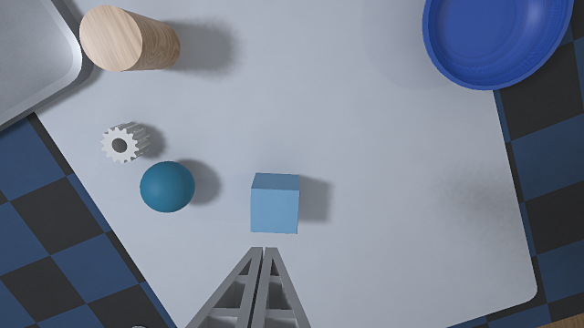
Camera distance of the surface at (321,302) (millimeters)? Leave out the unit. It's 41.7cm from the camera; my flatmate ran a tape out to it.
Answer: 417
